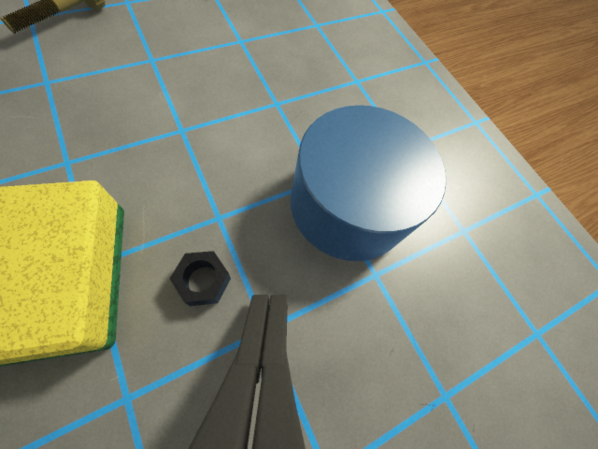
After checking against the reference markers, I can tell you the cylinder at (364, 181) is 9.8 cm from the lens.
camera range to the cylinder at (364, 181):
9.8 cm
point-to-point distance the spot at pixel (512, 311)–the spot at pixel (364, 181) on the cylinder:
8.2 cm
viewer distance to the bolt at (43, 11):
14.1 cm
